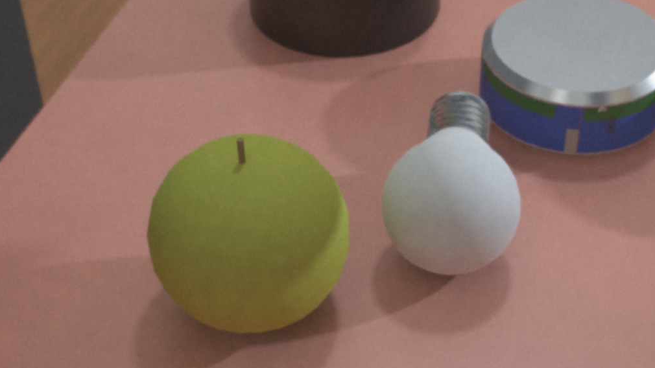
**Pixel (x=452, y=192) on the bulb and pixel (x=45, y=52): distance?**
About 1781 mm

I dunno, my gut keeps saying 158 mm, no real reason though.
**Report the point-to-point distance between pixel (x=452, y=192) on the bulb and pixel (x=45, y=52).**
About 1781 mm

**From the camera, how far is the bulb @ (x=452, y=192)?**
About 473 mm

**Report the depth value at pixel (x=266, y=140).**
About 470 mm

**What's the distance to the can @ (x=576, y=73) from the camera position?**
About 548 mm

